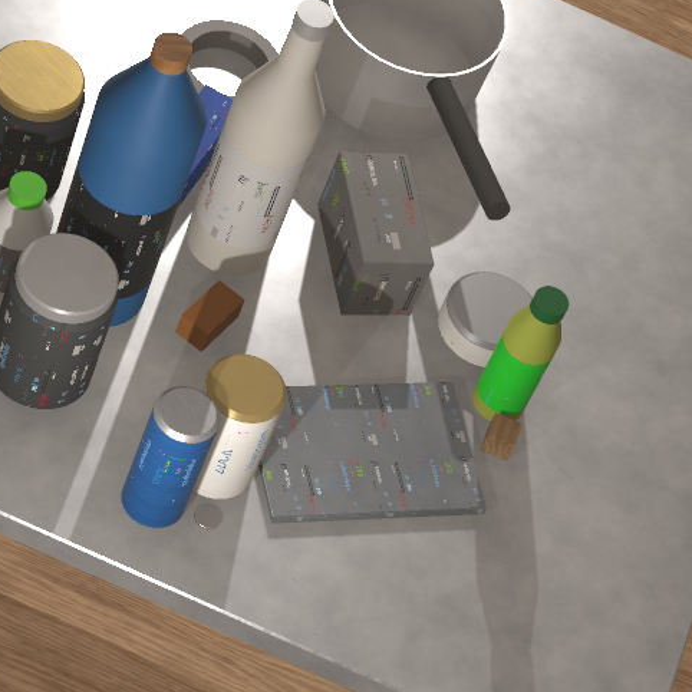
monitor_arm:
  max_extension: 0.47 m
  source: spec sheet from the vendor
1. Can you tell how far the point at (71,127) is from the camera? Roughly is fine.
2.5 m
